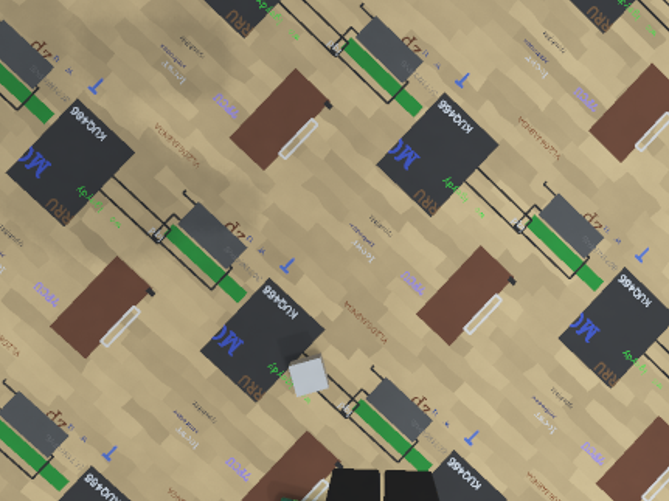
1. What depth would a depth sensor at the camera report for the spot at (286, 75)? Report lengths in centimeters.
39.2
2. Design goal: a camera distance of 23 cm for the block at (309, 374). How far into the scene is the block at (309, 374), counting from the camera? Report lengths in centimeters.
36.8
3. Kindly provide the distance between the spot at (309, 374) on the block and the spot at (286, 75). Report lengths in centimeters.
22.4
